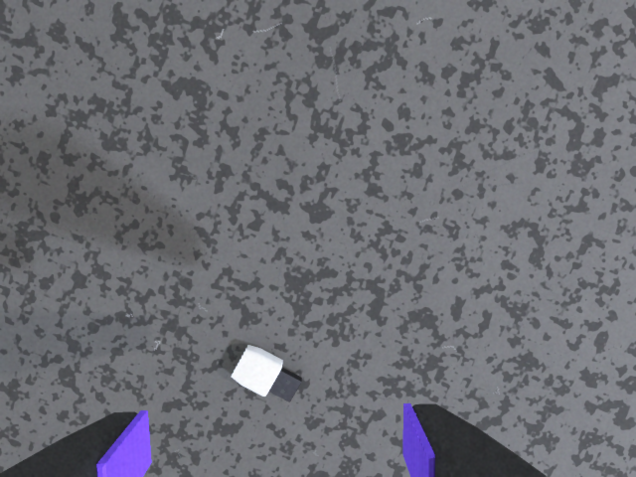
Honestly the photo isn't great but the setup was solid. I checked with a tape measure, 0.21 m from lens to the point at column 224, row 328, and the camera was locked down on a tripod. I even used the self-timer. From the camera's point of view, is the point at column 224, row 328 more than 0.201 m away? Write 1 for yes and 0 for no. 1
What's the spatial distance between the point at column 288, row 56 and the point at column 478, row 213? 0.131 m
